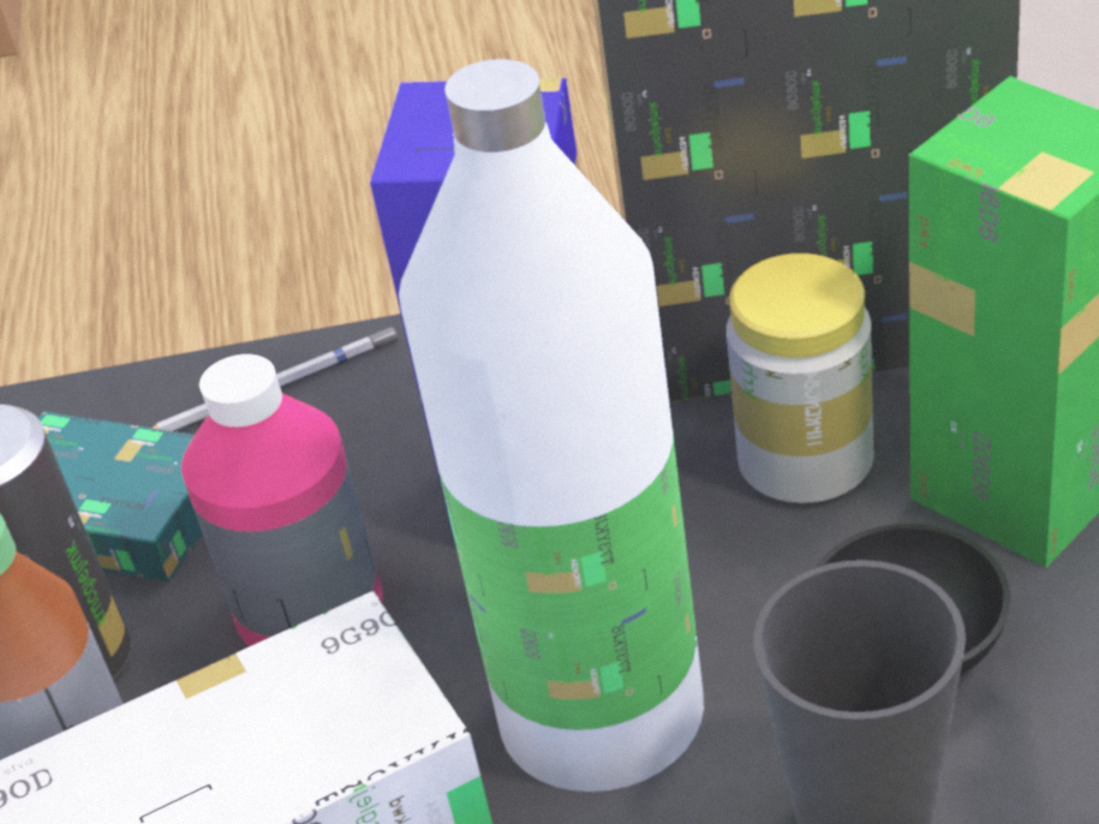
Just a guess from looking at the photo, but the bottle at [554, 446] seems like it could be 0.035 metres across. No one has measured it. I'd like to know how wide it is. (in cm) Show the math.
Distance ≈ 69.5 cm
Edge pixels: (435, 451), (667, 397)
Size in pixels = √((667 − 435)² + (451 − 397)²) = 238 px
Focal length ≈ 1940 px
Real size = distance × size in pixels / focal length = 69.5 × 238 / 1940 = 8.5 cm
